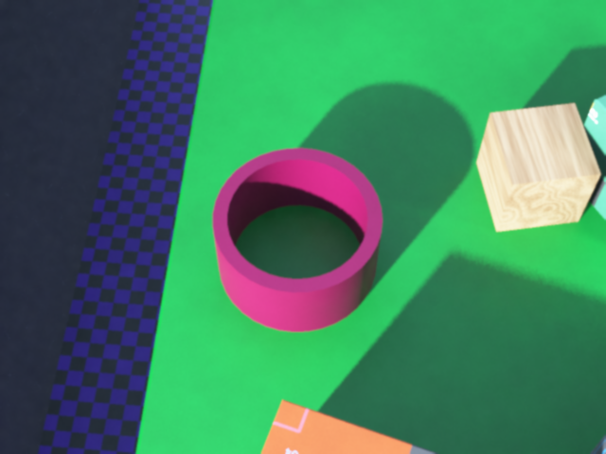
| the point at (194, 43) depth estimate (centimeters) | 185 |
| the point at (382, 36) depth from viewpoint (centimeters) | 65.2 |
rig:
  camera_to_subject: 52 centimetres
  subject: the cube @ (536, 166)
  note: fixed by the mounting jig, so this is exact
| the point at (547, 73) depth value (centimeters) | 61.7 |
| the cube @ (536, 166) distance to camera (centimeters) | 52 |
